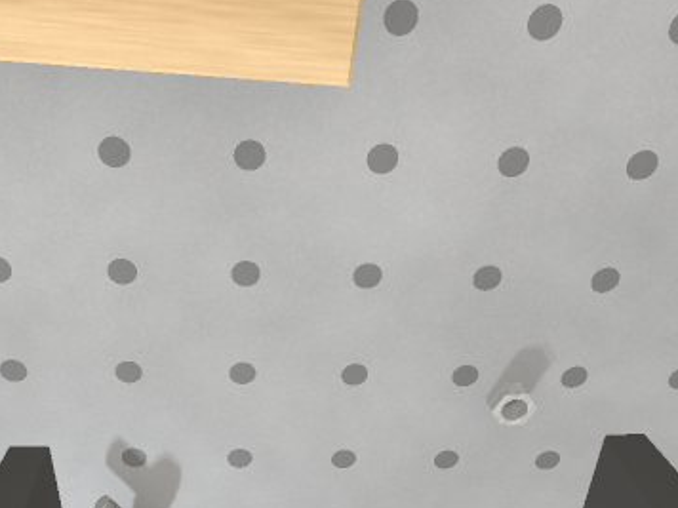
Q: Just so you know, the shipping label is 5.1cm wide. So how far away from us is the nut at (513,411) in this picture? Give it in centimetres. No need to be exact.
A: Relative to the camera, the nut at (513,411) sits at a depth of 18cm.
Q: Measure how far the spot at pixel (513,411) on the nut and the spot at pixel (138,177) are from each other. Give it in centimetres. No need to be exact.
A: Measured in 3D, the distance from the spot at pixel (513,411) on the nut to the spot at pixel (138,177) is 11cm.
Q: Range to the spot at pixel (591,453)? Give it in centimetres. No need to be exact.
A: The distance between the lens and the spot at pixel (591,453) is 19cm.
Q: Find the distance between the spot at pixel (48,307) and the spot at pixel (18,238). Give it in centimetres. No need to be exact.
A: The segment joining the spot at pixel (48,307) and the spot at pixel (18,238) has a length of 2cm.
